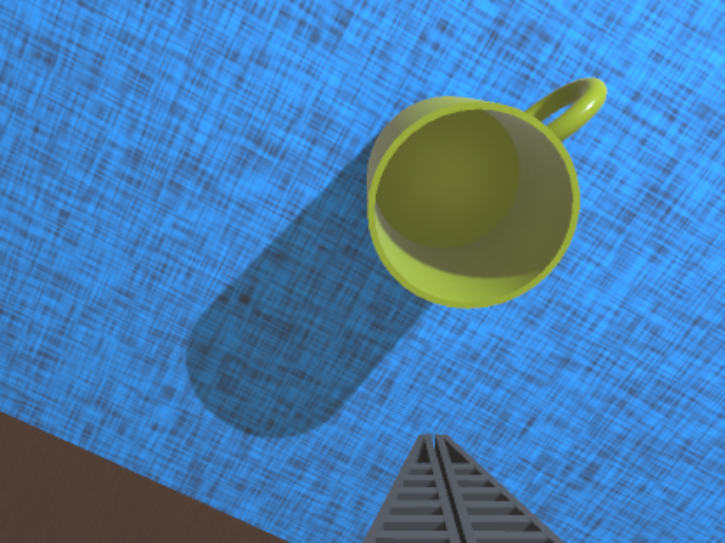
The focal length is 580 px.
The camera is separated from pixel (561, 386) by 38 cm.
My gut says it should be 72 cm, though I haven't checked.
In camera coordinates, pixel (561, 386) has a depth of 38 cm.
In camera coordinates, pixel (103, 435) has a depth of 39 cm.
